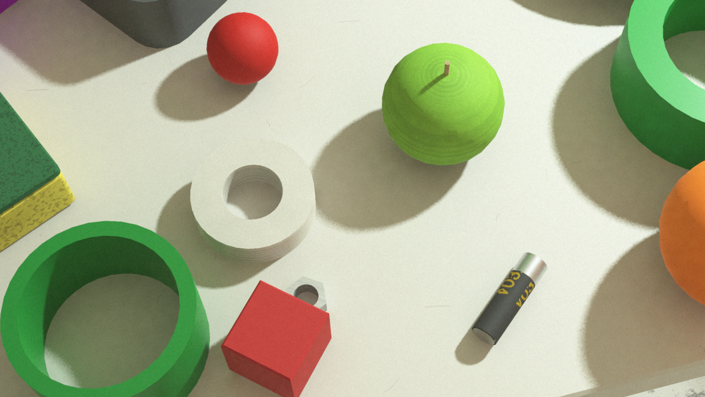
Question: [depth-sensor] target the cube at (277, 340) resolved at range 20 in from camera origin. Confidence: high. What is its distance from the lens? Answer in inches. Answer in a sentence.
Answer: The distance between the lens and the cube at (277, 340) is 20 in.

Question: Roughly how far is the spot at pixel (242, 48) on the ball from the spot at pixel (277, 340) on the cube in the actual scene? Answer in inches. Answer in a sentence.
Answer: A straight line from the spot at pixel (242, 48) on the ball to the spot at pixel (277, 340) on the cube would be 6.4 in long.

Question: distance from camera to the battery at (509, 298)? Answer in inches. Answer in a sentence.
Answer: Along the camera's viewing axis, the battery at (509, 298) is 21.3 in out.

